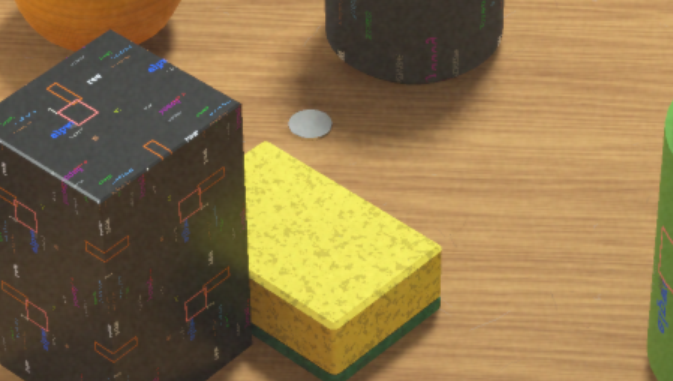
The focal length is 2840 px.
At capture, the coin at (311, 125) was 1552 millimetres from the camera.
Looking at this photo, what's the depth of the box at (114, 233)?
About 1289 millimetres.
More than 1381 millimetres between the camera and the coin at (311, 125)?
Yes.
